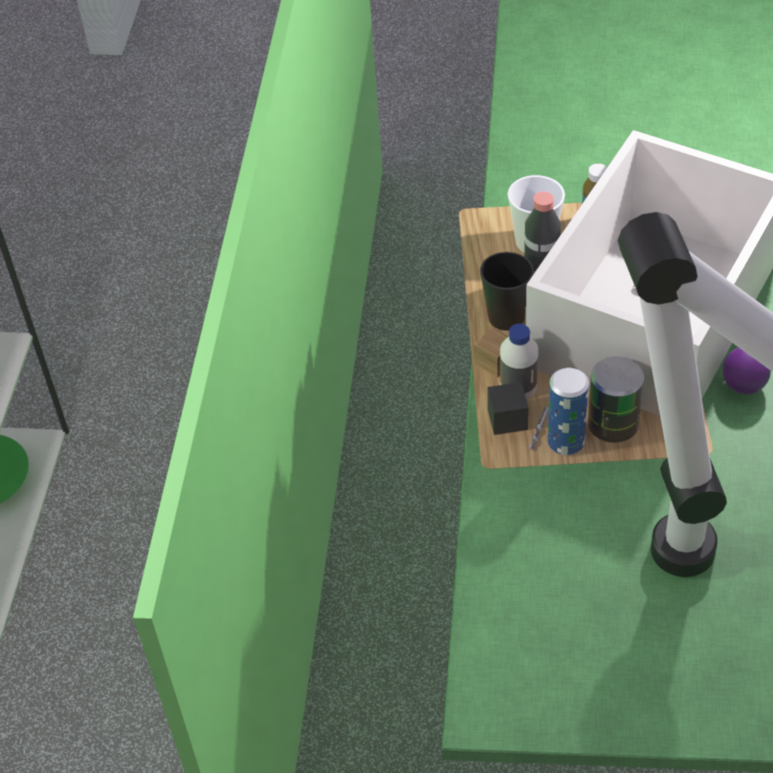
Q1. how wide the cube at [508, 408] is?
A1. 6 cm

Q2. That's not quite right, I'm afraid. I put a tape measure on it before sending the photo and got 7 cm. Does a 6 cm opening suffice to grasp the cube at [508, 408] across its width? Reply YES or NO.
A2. NO

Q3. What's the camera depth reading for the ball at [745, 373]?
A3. 265 cm

